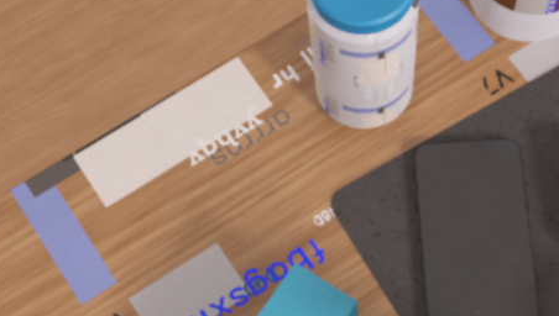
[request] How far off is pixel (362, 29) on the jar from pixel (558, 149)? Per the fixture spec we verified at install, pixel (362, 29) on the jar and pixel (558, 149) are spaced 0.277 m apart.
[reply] 0.277 m
